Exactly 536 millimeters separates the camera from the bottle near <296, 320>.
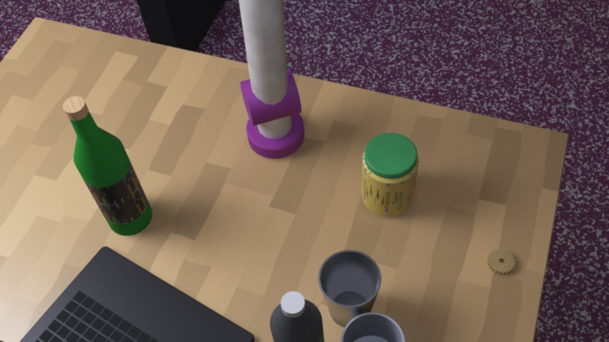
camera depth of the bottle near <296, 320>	536 millimeters
